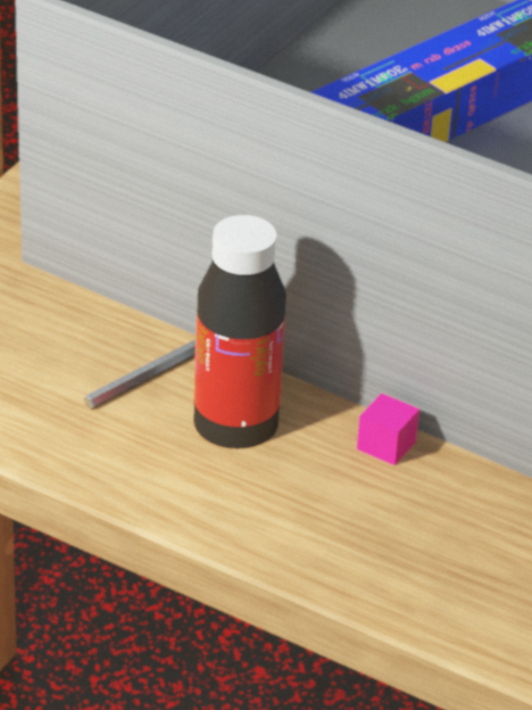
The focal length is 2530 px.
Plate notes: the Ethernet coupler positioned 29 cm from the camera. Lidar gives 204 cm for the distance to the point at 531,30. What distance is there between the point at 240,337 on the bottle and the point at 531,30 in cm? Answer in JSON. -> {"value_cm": 51.9}
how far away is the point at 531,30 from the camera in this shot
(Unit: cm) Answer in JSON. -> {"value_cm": 204}
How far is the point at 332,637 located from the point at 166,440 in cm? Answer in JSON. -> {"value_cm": 19.8}
